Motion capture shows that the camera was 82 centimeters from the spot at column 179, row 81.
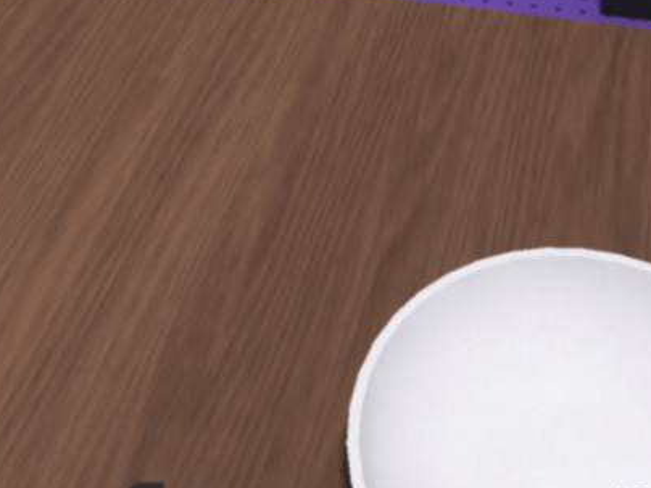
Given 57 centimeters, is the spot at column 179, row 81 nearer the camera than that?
No

